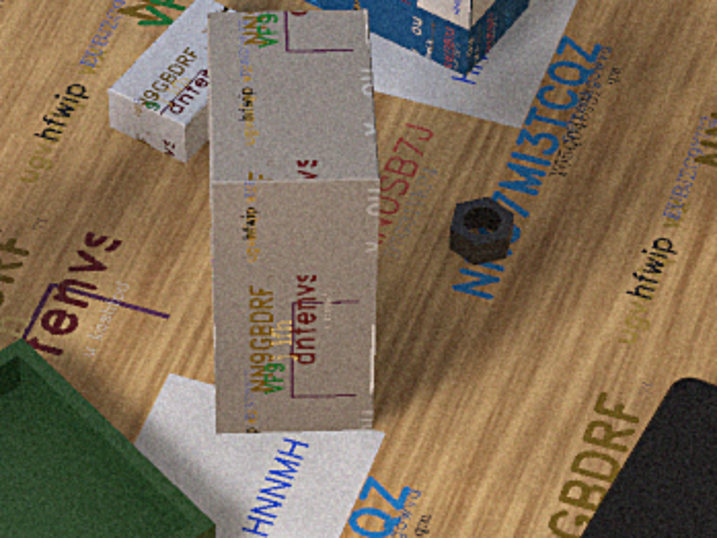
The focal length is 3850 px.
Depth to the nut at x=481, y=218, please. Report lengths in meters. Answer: 1.69 metres
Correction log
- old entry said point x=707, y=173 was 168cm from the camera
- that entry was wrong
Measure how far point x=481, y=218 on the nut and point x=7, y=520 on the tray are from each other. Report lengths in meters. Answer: 0.26 metres
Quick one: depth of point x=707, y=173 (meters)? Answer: 1.71 metres
